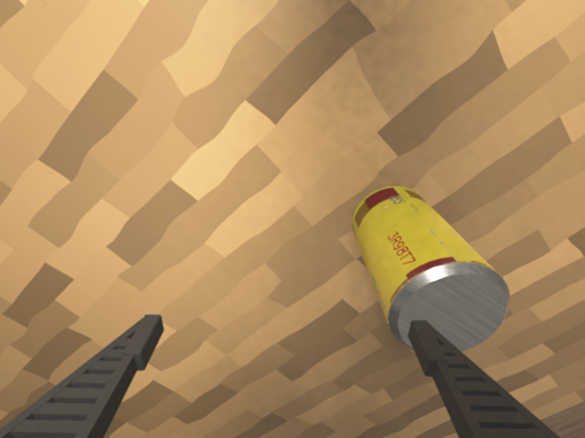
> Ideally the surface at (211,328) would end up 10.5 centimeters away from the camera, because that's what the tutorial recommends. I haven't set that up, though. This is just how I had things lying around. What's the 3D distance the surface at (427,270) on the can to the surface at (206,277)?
roughly 21.4 centimeters
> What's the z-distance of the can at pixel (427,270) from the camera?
The depth is 16 centimeters.
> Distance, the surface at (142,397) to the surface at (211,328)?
Close to 15.1 centimeters.
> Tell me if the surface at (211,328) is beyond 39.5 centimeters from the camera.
No
